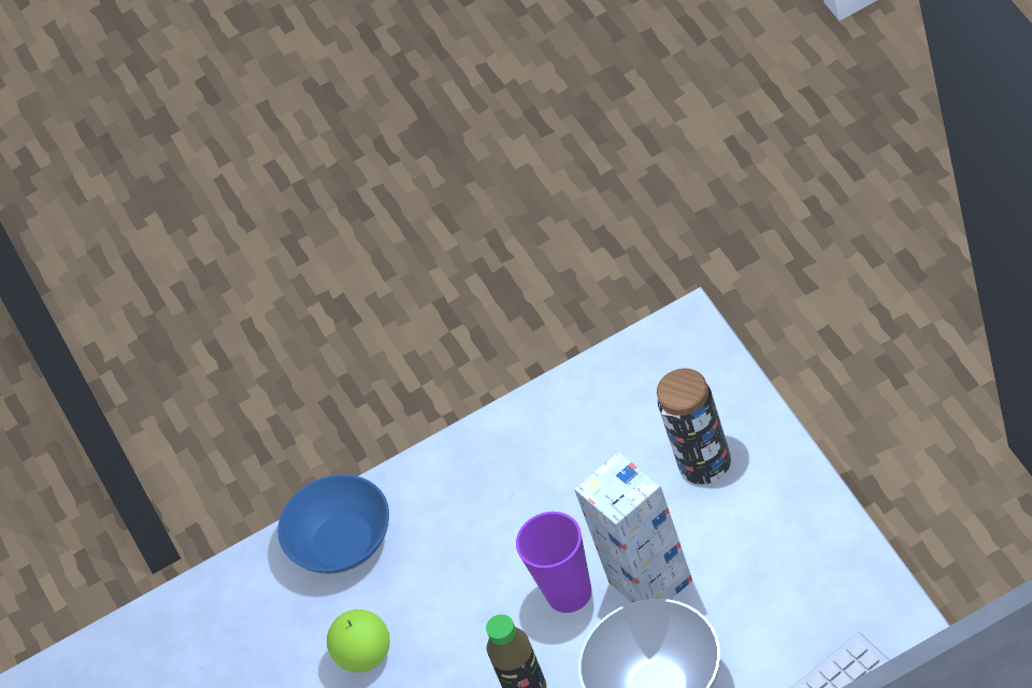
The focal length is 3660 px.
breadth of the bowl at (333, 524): 0.4 ft
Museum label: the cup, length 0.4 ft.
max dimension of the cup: 0.4 ft
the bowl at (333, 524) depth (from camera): 14.5 ft
